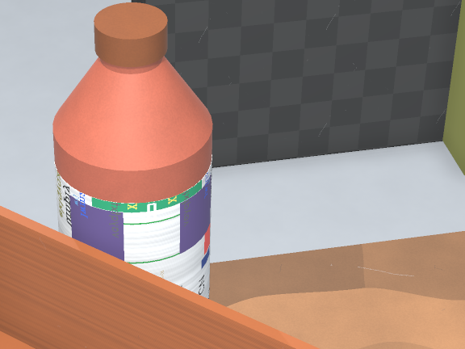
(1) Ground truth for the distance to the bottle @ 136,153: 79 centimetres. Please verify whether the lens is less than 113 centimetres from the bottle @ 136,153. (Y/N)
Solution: Y.
